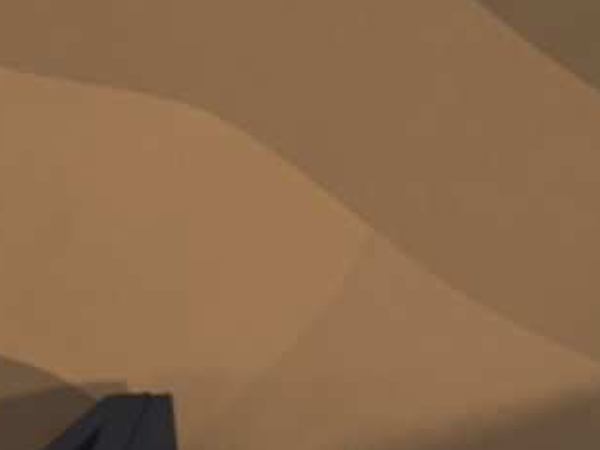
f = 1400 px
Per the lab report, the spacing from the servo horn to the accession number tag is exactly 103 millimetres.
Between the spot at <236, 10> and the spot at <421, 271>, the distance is 34 millimetres.
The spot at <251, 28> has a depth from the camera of 148 millimetres.
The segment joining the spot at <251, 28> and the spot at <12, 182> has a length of 29 millimetres.
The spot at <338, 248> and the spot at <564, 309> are 25 millimetres apart.
